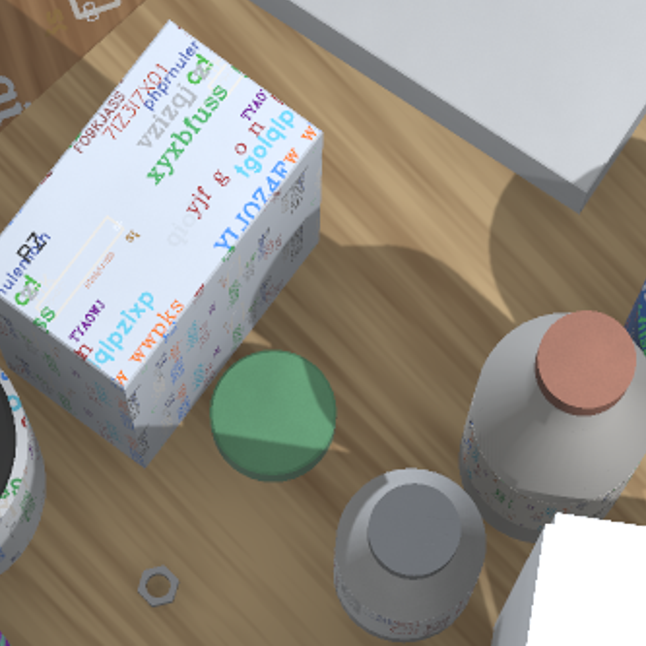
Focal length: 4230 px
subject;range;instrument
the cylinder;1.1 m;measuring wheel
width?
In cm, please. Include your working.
Depth ~ 110.0 cm (your figure)
Endpoints: (210, 416), (334, 416)
Apparent size = 334 - 210 = 124 px
Real size = depth * apparent size / focal length = 110.0 * 124 / 4230 = 3.2 cm
